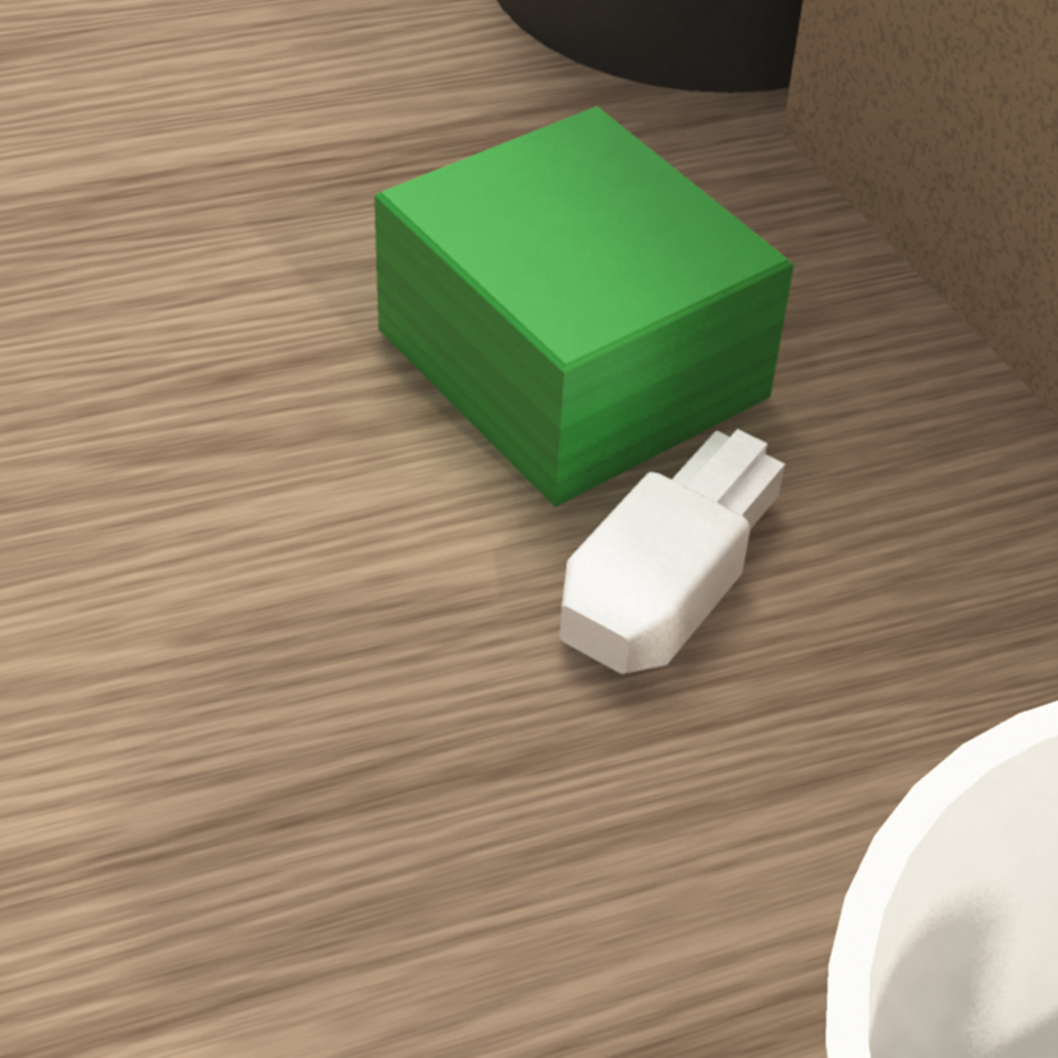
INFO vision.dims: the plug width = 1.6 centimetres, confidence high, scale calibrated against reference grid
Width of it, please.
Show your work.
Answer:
Real span ≈ 1.6 cm (your figure)
No estimate is needed, so the answer is 1.6 cm.
